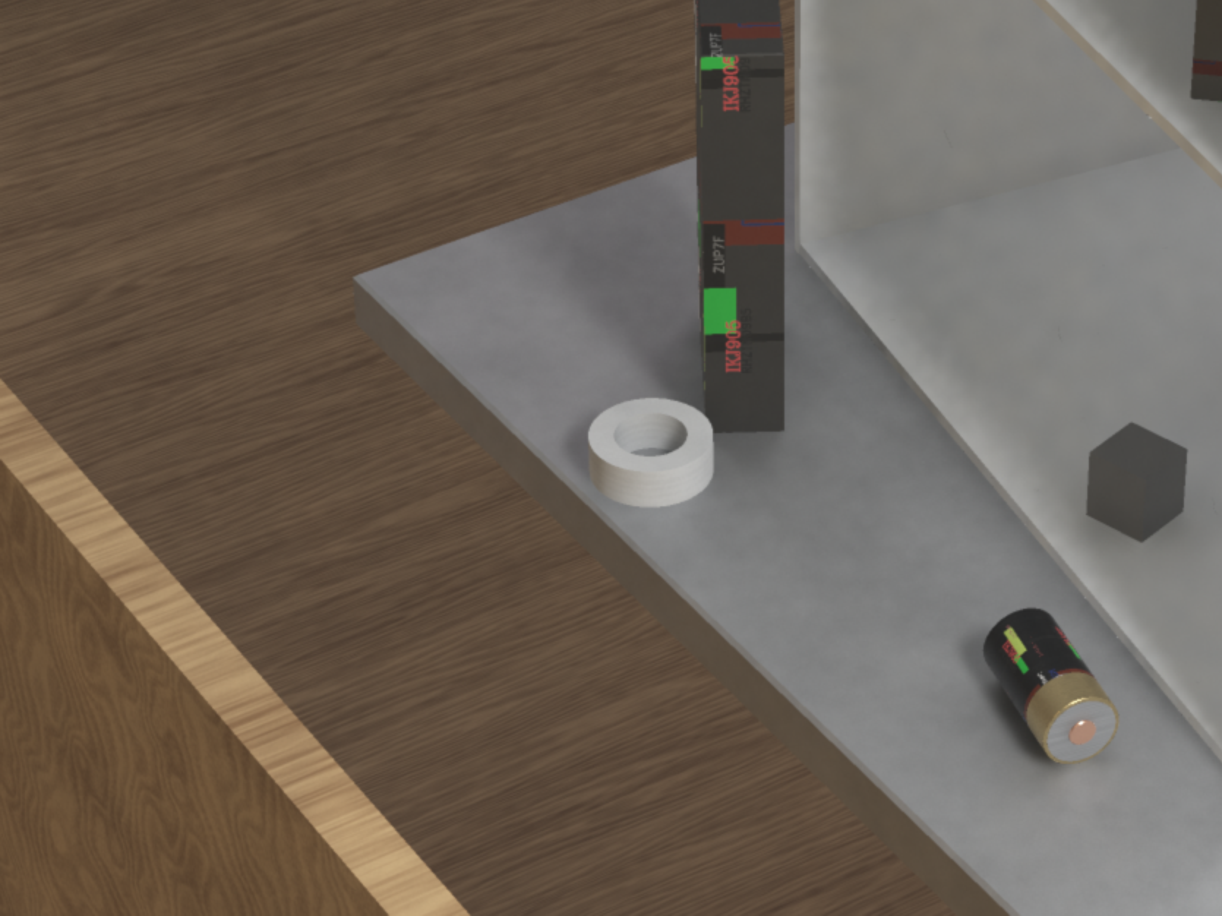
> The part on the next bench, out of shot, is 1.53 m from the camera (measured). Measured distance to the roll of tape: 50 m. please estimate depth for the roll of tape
50 m can't be right. It looks like about 1.76 m.
